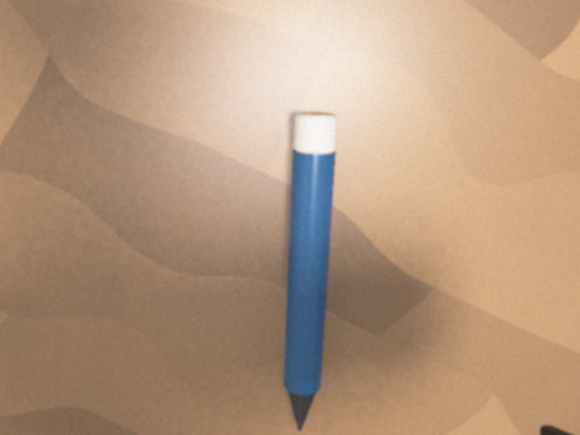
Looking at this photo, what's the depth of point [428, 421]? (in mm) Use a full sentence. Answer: Point [428, 421] has a depth from the camera of 260 mm.
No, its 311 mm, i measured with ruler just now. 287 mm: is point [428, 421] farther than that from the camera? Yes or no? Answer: yes
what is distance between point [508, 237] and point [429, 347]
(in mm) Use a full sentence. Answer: Measured in 3D, the distance from point [508, 237] to point [429, 347] is 67 mm.
